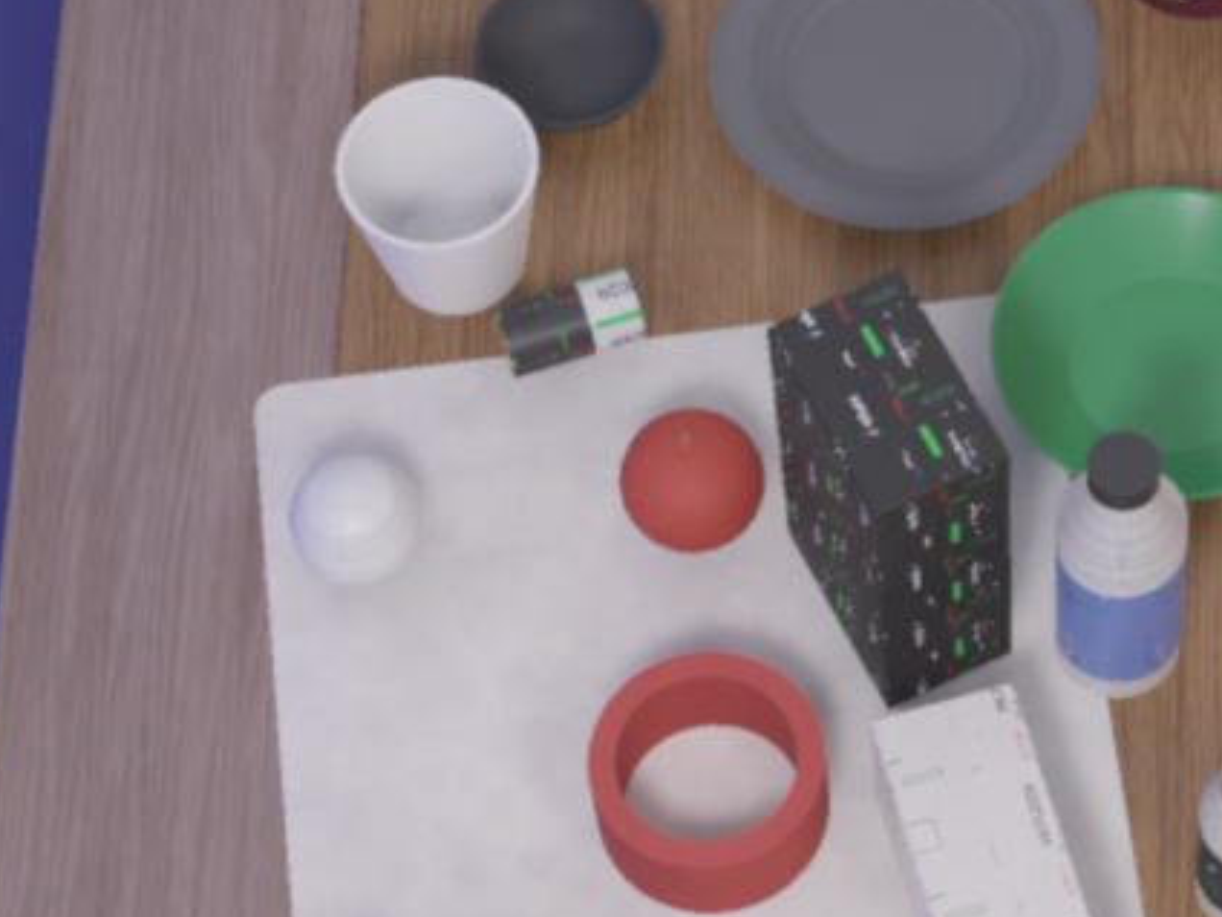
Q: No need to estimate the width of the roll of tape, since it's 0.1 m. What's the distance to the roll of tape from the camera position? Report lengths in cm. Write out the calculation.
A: Real size = 10.0 cm (given)
Endpoints: (589, 782), (825, 782)
Size in the image = 825 - 589 = 236 px
Focal length: about 4480 px
Depth = focal length * real size / size in the image = 4480 * 10.0 / 236 = 189.8 cm
